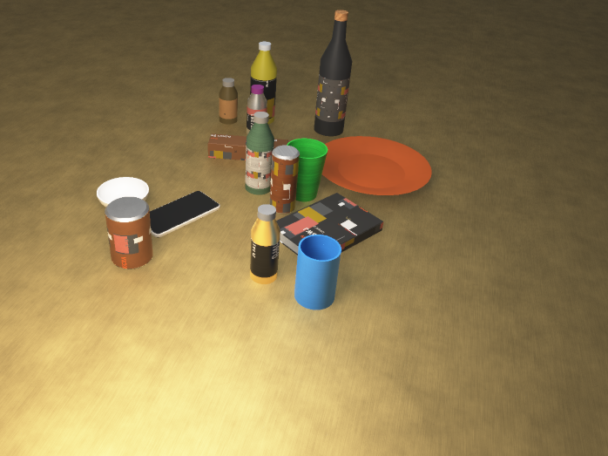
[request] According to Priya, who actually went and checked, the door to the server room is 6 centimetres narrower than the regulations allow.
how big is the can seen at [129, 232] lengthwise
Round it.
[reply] 12 centimetres
